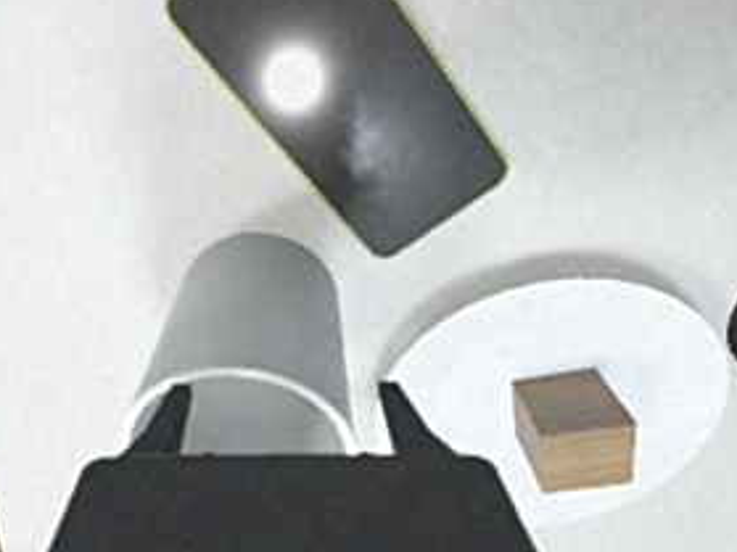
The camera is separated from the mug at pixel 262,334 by 0.17 m.
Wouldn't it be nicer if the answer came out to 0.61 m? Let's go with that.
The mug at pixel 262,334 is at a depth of 0.17 m.
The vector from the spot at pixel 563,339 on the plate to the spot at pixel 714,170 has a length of 0.1 m.
